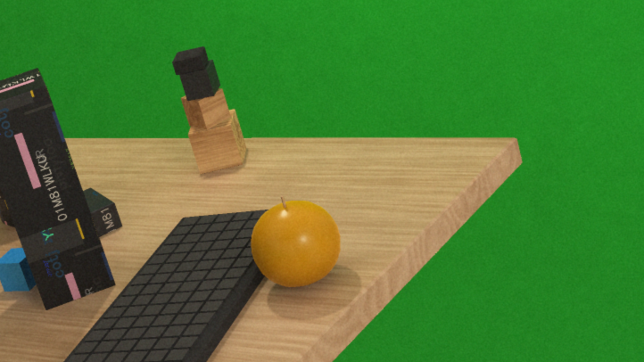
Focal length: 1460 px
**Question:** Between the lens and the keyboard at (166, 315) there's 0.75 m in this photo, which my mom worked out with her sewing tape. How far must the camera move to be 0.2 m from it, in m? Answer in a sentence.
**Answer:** That comes to 0.55 m.

